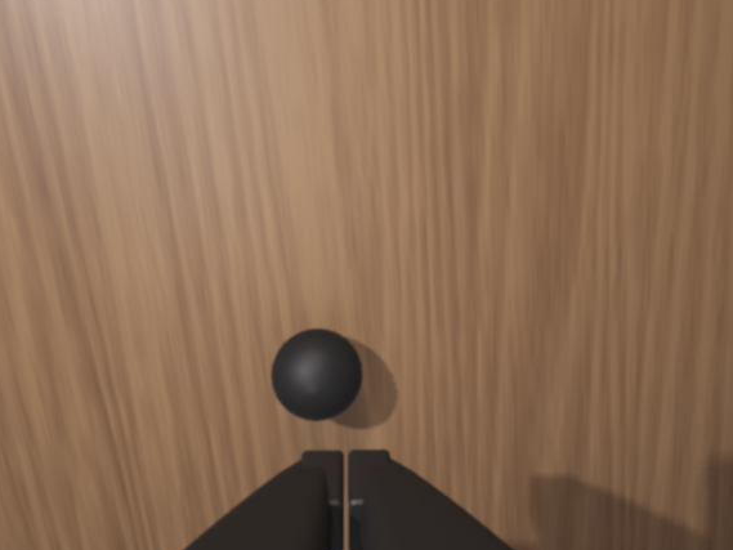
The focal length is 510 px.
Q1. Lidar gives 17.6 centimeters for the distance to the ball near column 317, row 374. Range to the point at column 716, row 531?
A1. 23.6 centimeters

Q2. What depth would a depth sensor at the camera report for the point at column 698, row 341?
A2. 21.5 centimeters

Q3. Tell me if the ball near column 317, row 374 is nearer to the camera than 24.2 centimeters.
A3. yep

